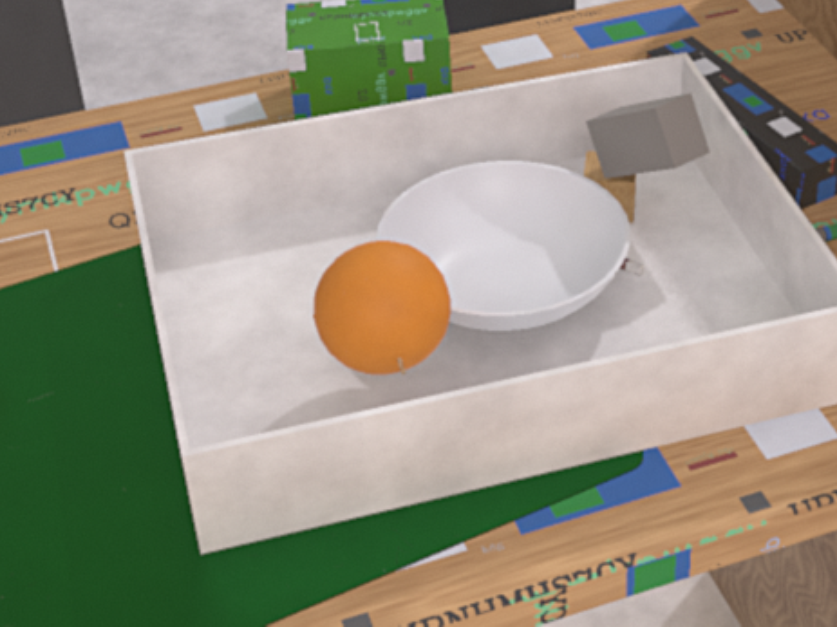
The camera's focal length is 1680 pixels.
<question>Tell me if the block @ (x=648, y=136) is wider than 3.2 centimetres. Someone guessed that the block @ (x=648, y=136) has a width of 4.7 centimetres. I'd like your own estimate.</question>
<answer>Yes.</answer>
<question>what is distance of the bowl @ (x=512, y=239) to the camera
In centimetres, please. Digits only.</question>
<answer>115.1</answer>
